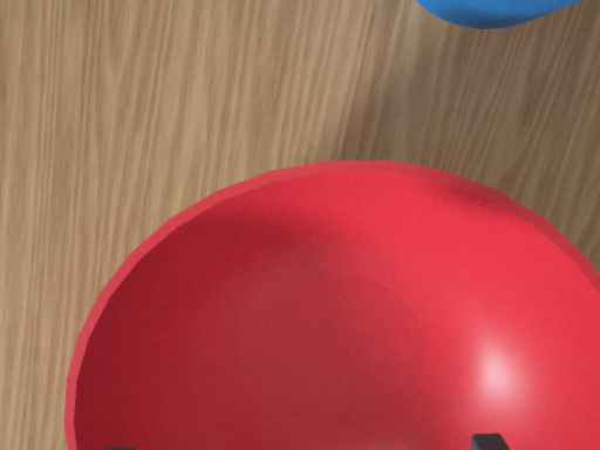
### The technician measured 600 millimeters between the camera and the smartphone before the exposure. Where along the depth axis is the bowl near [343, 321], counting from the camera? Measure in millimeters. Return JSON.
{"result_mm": 200}

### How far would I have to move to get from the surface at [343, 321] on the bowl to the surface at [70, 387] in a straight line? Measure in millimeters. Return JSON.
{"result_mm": 102}

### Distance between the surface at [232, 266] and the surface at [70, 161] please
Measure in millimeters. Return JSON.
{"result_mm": 76}

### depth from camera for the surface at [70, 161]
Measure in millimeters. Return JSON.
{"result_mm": 190}

